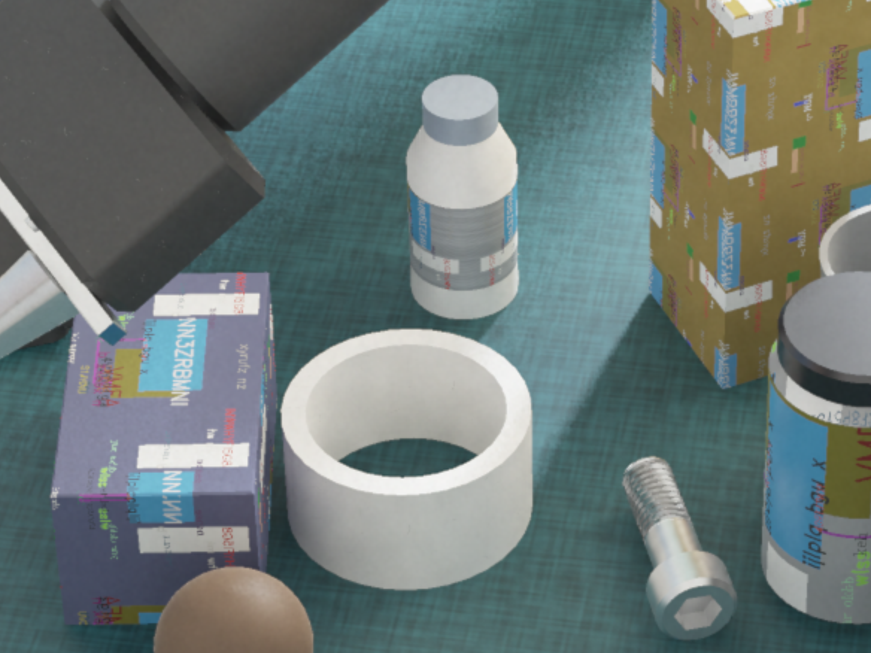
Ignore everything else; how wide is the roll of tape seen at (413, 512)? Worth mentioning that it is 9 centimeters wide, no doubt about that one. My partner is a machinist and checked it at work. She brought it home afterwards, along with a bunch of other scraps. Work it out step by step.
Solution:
Physical size ≈ 9.0 cm (given)
So the width is 9.0 cm.
